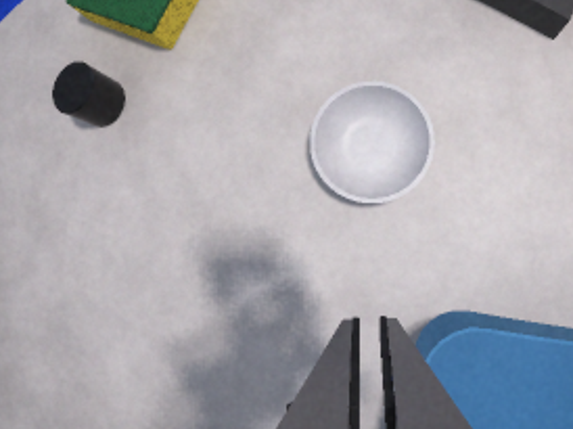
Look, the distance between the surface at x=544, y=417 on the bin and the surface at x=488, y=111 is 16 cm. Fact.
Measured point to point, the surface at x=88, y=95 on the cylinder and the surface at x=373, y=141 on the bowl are 14.5 cm apart.
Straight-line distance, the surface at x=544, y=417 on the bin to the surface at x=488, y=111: 16 cm.
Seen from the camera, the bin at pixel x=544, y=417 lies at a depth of 19.7 cm.
